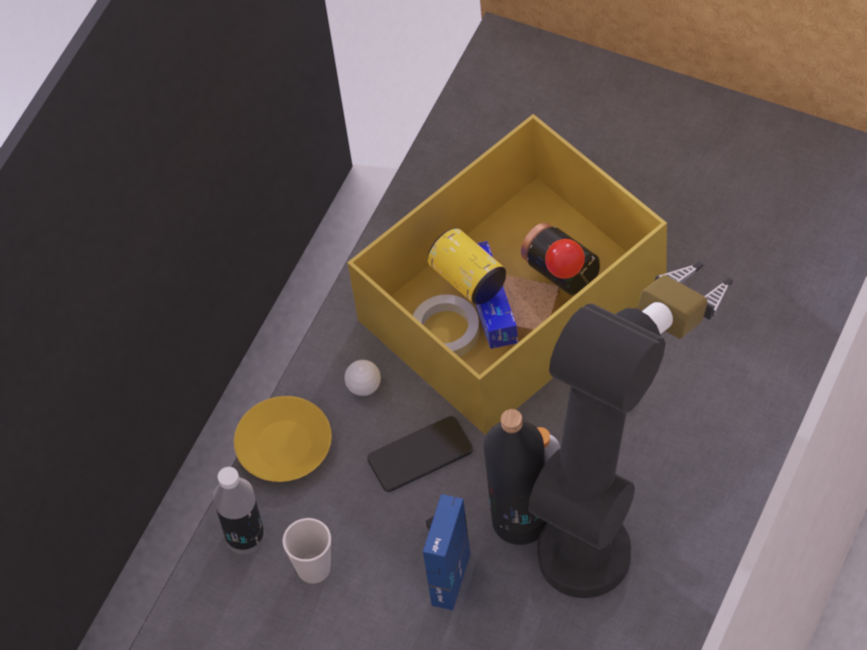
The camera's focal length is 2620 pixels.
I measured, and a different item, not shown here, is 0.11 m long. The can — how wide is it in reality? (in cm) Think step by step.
Distance ≈ 407.4 cm
Edges: (451, 284), (482, 248)
Span in pixels = √((482 - 451)² + (284 - 248)²) = 48 px
True span = distance · span in pixels / focal length = 407.4 · 48 / 2620 = 7.5 cm
